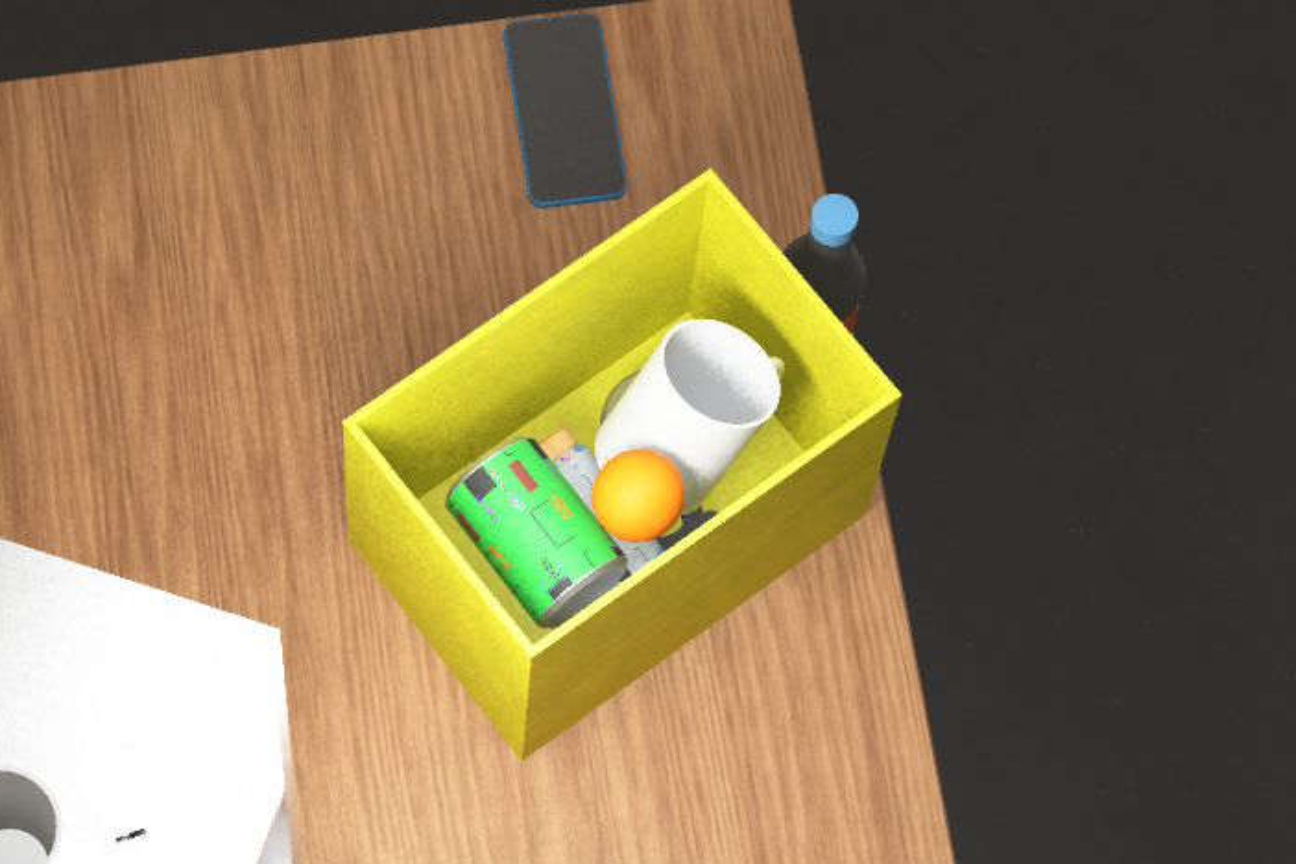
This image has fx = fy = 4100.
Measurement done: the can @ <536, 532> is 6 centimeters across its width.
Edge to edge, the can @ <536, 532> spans 6 centimeters.
